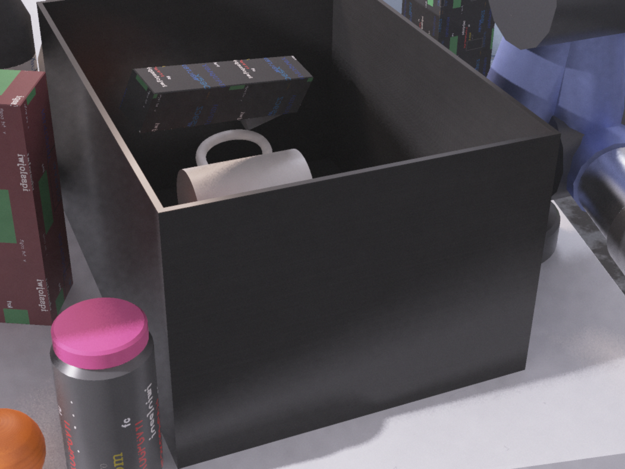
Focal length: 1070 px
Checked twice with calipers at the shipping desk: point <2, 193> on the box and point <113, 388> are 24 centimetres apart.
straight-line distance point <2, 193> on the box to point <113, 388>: 24 centimetres
